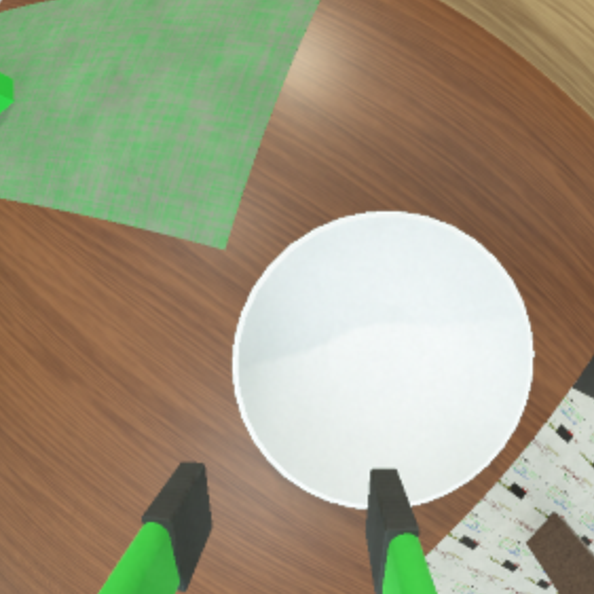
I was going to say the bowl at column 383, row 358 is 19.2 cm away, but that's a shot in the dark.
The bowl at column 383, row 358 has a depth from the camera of 27.9 cm.
